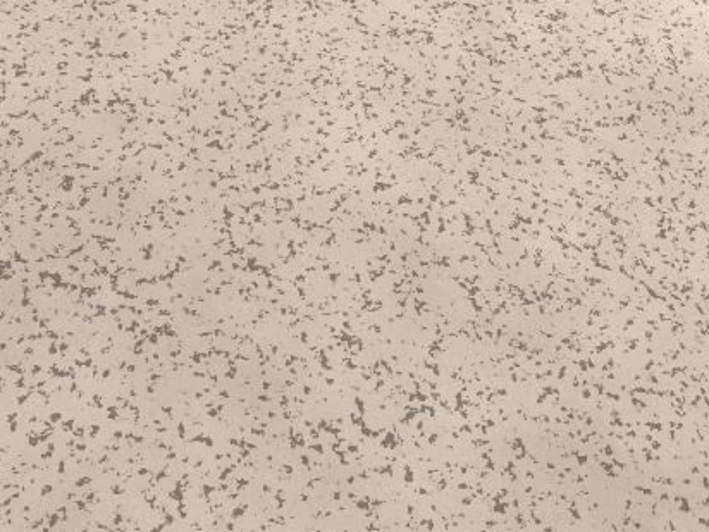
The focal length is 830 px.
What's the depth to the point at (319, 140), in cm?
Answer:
24.6 cm
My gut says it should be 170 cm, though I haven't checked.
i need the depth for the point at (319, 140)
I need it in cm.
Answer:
24.6 cm
